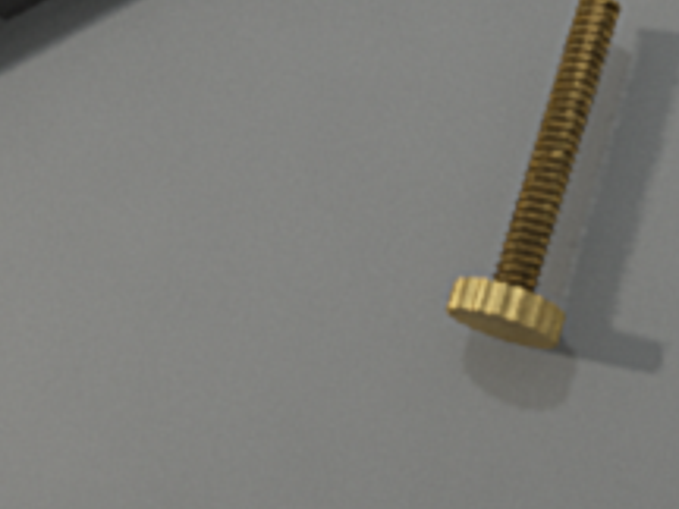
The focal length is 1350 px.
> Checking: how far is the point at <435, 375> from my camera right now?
4.6 in.
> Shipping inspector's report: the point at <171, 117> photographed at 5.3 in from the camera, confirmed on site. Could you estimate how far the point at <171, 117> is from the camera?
5.3 in.
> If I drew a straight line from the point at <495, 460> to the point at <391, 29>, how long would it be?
1.7 in.
